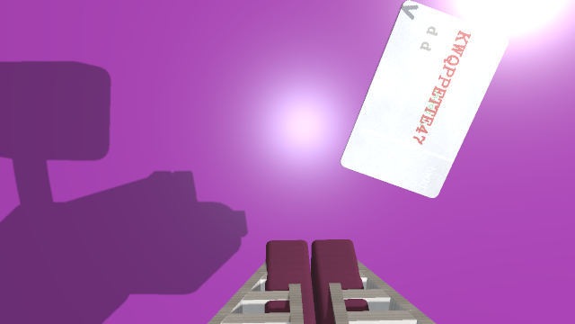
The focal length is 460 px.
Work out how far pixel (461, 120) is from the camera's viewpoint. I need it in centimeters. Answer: 22.9
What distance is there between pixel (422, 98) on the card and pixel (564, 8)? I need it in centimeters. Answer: 7.6
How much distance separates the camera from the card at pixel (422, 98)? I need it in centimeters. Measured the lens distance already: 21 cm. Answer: 21
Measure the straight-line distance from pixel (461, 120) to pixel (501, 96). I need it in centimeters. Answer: 2.1
